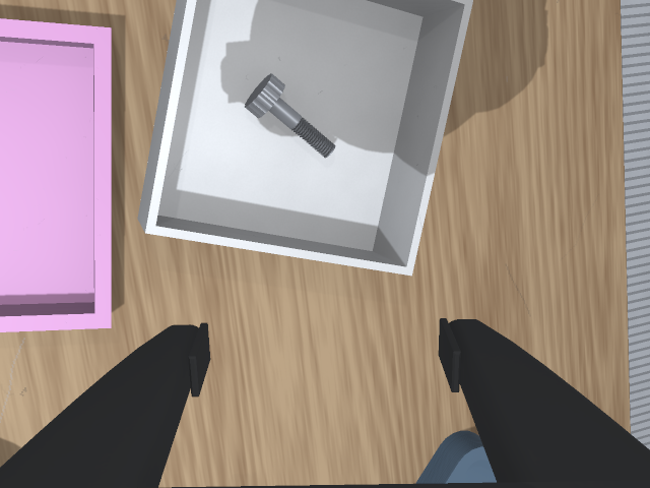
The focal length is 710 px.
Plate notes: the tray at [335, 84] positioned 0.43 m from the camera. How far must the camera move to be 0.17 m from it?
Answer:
That comes to 0.26 m.
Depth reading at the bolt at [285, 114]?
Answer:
The bolt at [285, 114] sits 0.406 m from the camera.
